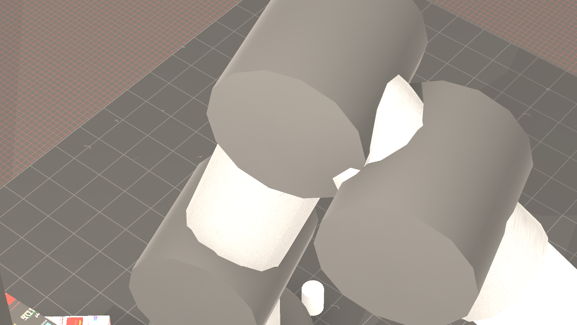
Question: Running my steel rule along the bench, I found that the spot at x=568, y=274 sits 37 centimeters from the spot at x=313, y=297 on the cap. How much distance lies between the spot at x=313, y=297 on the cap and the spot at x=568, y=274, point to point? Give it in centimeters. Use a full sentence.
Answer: The straight-line distance between the spot at x=313, y=297 on the cap and the spot at x=568, y=274 is 37 centimeters.

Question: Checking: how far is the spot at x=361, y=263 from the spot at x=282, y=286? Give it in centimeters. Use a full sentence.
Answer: The straight-line distance between the spot at x=361, y=263 and the spot at x=282, y=286 is 23 centimeters.

